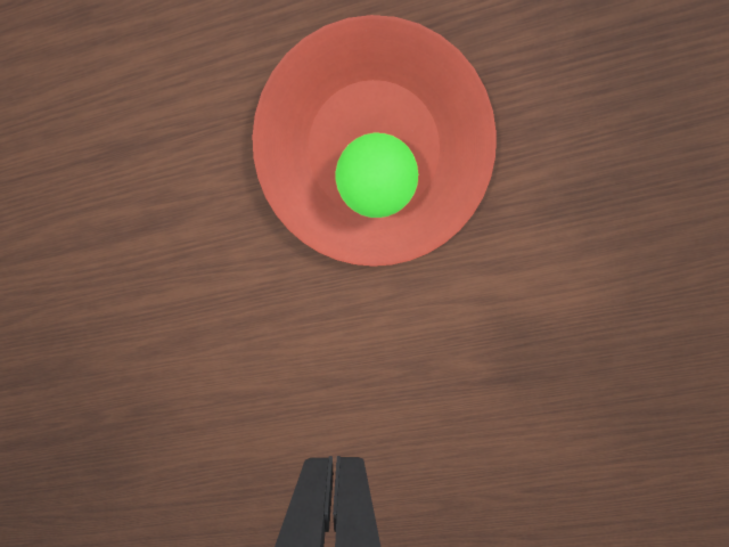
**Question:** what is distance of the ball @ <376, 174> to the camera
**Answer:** about 306 mm

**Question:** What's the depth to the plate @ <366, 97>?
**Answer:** about 343 mm

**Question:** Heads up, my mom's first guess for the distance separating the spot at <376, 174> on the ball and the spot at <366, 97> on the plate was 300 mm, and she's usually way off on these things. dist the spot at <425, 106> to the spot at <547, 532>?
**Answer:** about 597 mm

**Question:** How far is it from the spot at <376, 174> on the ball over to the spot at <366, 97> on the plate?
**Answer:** about 82 mm

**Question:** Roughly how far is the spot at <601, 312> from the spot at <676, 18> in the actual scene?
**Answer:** about 257 mm

